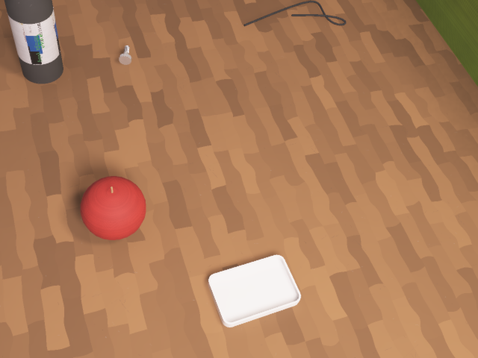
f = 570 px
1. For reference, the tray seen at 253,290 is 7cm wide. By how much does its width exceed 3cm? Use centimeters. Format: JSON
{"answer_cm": 4}
